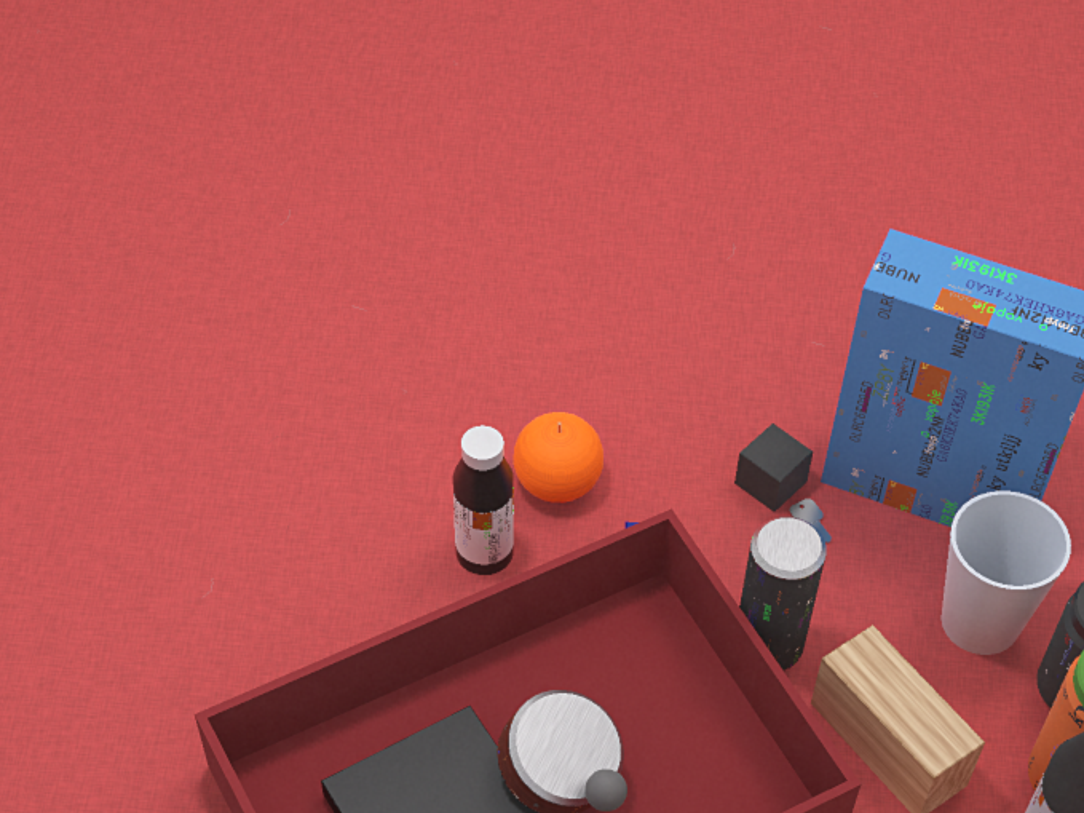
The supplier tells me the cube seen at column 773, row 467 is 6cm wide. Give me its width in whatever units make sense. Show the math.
Real size: about 6.0 cm (from the question)
So the width is 6.0 cm.
